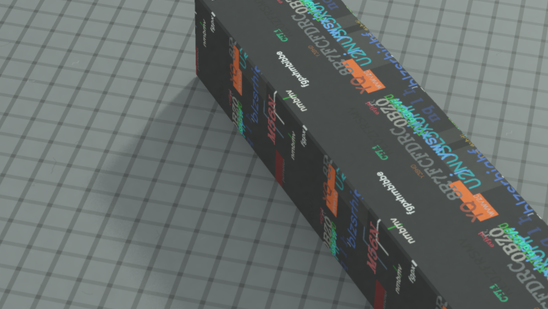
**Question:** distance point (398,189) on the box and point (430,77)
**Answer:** 119 mm

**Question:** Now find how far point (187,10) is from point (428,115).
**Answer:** 150 mm

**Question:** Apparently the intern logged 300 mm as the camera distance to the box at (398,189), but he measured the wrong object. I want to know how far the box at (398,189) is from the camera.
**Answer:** 511 mm

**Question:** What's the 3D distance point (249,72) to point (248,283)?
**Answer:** 80 mm

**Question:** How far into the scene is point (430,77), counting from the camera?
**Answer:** 620 mm

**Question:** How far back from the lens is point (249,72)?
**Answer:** 564 mm

